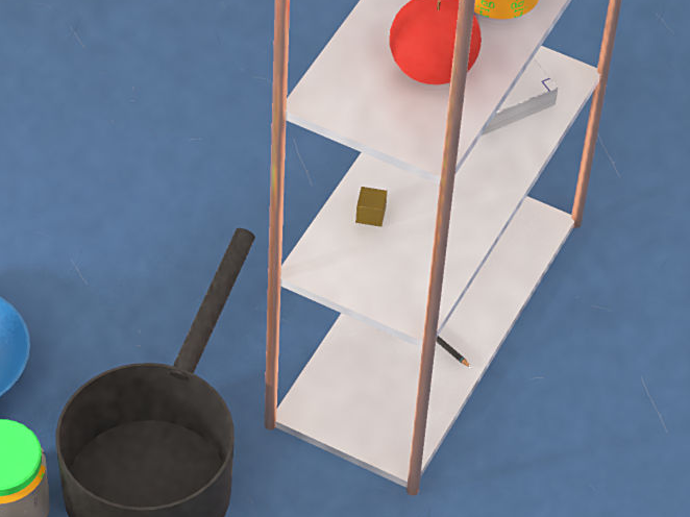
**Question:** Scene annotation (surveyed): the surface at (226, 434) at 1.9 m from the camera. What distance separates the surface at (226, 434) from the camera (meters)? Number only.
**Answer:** 1.9

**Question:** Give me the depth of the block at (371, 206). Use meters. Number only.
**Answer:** 1.8

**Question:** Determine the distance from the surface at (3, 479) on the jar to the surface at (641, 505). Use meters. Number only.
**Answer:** 0.5

